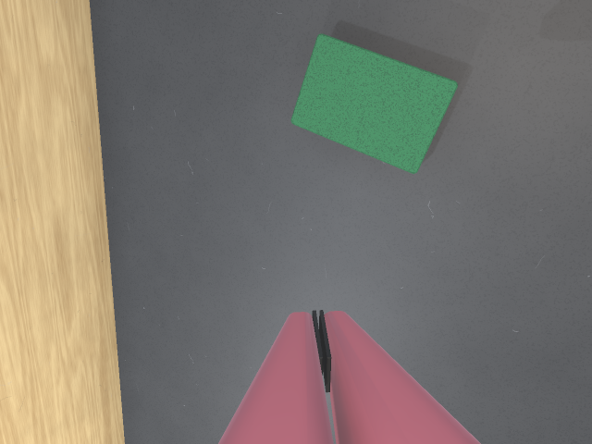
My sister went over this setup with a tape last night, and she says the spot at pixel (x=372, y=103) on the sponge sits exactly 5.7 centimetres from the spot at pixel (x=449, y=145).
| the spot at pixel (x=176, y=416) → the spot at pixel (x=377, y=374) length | 42.2 centimetres |
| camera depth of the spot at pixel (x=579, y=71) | 22 centimetres |
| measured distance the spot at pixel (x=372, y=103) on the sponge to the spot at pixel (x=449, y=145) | 5.7 centimetres |
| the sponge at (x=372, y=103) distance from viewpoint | 23.9 centimetres |
